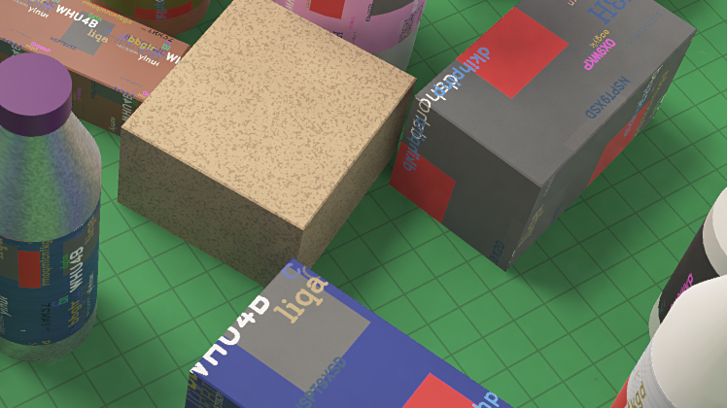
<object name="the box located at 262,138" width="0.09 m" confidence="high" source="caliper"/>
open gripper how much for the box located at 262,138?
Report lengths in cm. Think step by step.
Actual size ≈ 9.0 cm (as stated)
There's nothing to calculate: the width is 9.0 cm.
